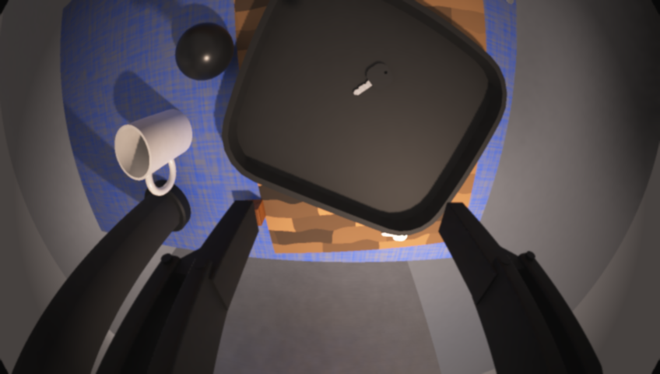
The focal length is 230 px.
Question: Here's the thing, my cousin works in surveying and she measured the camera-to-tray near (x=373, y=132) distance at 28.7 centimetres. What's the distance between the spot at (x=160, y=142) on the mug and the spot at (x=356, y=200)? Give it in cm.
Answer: 27.4 centimetres

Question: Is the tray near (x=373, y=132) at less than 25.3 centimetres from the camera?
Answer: Nope

